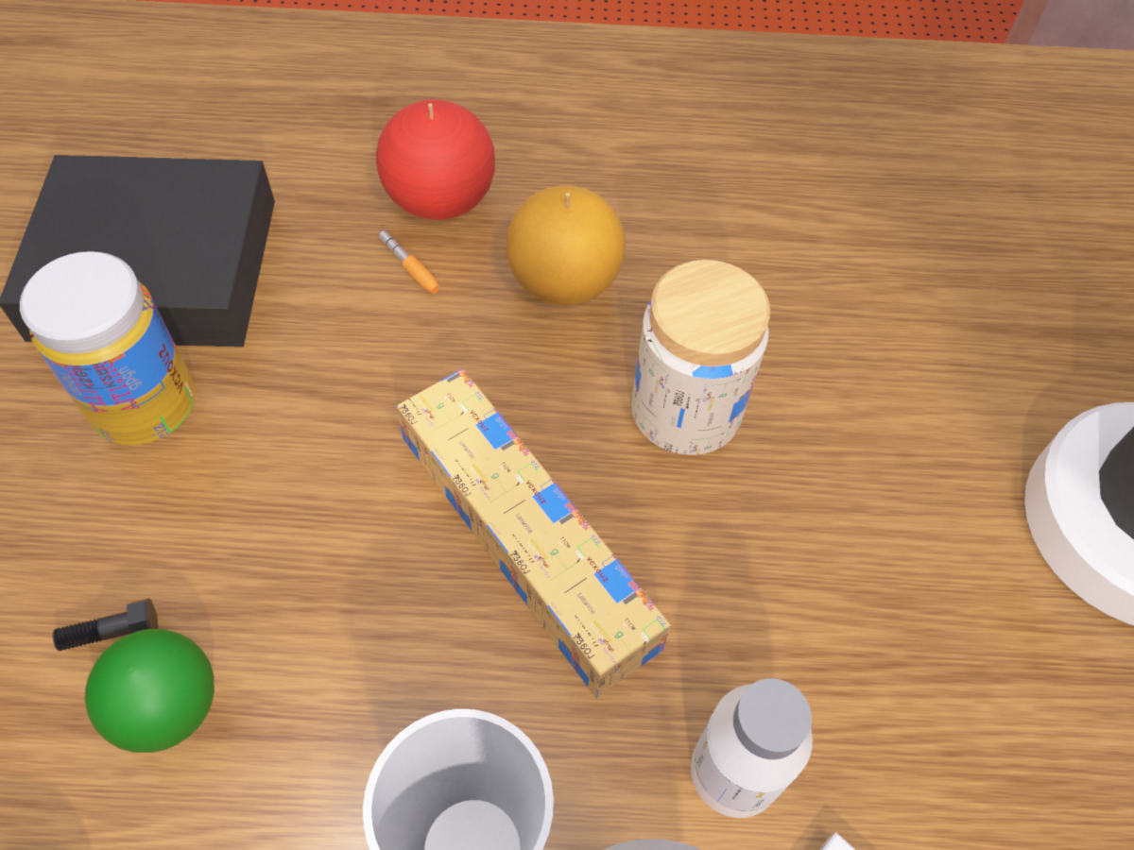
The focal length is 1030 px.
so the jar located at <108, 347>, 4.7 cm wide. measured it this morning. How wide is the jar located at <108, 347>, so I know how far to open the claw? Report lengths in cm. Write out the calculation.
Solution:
Physical size ≈ 4.7 cm (as stated)
So the width is 4.7 cm.
